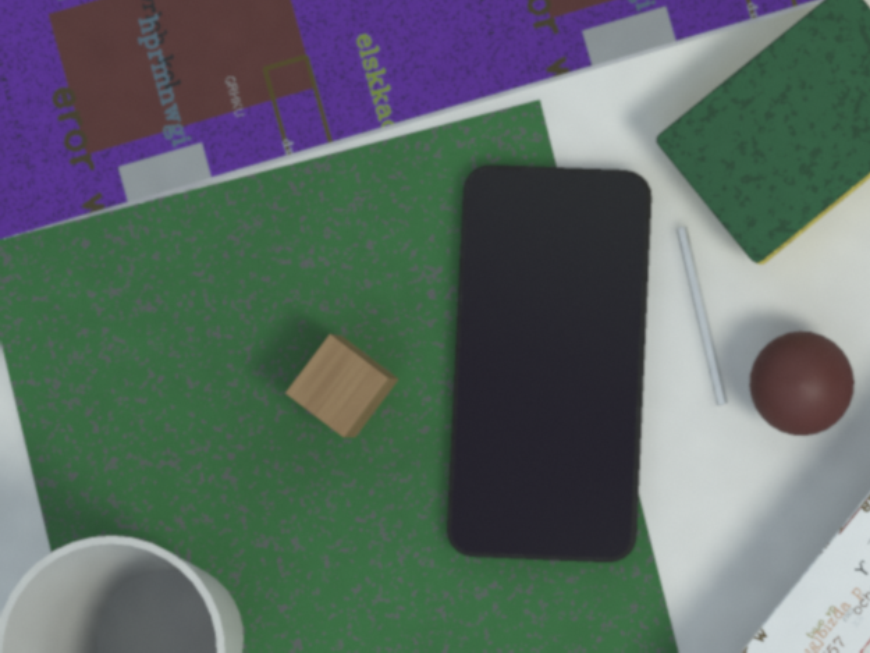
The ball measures 0.04 m across.
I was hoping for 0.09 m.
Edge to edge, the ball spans 0.04 m.
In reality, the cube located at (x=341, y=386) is 0.03 m wide.
